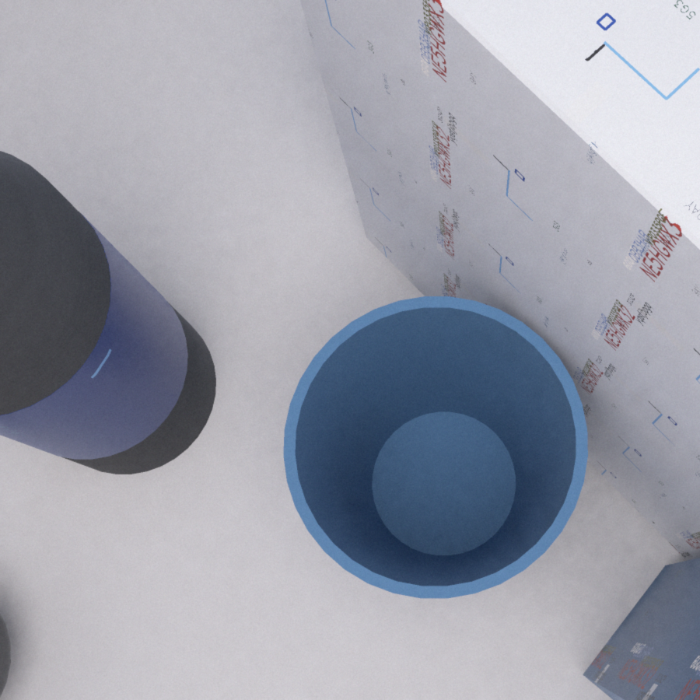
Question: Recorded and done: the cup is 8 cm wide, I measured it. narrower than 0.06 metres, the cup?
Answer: Nope.

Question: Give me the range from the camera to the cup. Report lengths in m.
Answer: 0.386 metres.

